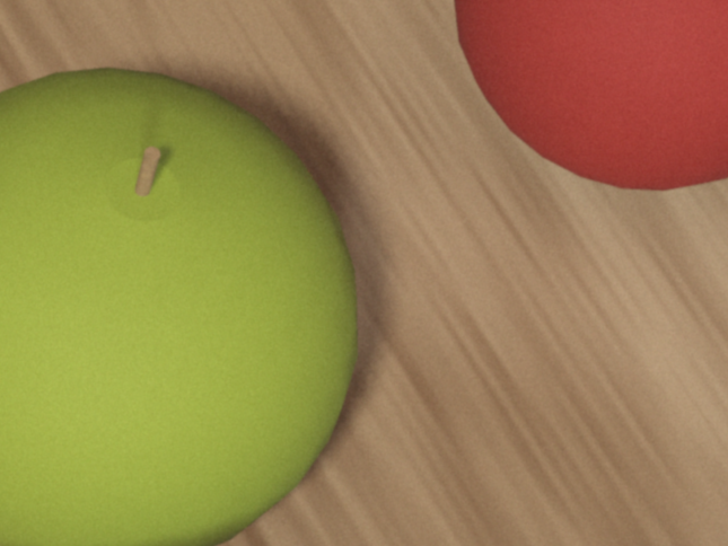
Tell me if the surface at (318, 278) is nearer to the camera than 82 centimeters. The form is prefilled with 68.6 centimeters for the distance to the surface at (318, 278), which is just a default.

Yes.

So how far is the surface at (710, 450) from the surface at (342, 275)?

10.1 centimeters.

